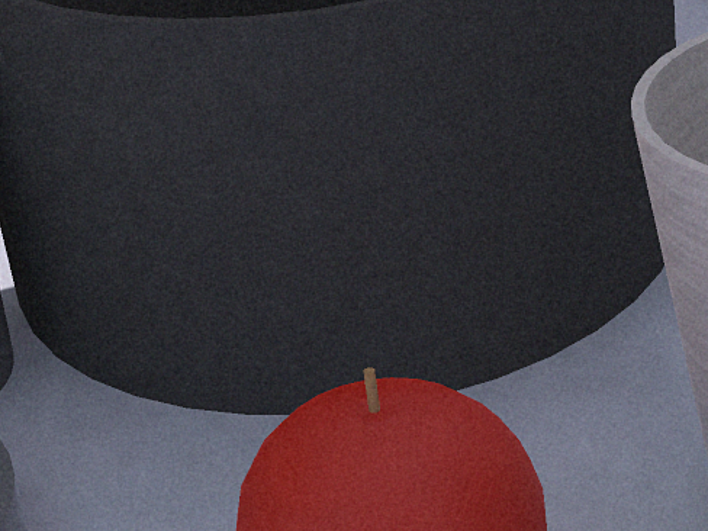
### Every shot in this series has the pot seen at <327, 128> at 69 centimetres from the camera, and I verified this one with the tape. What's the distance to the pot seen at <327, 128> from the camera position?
Based on your figure, 69 centimetres.

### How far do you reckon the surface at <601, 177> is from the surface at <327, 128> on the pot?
I get 8.4 centimetres.

